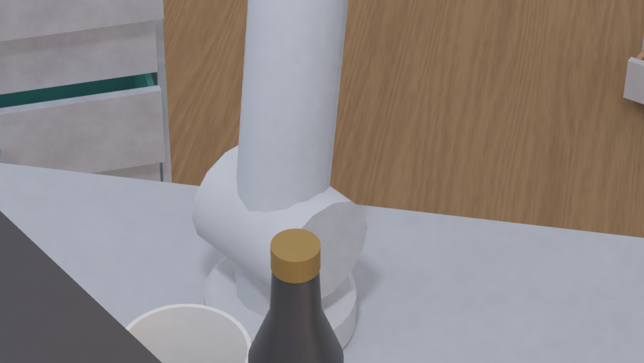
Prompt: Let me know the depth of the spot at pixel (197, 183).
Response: 284.2cm

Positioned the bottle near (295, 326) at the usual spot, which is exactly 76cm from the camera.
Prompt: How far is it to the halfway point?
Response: 38cm

